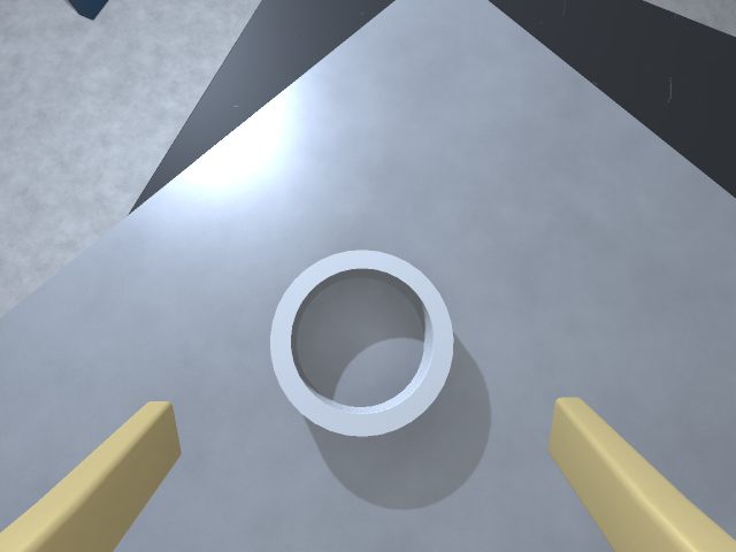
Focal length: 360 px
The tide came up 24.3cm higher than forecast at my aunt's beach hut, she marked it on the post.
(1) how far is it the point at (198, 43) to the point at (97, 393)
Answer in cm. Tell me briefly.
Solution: Looks like 140.8cm.
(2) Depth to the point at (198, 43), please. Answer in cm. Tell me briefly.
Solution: I'd estimate 122cm.
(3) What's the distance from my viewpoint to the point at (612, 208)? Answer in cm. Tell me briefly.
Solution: Close to 24.2cm.
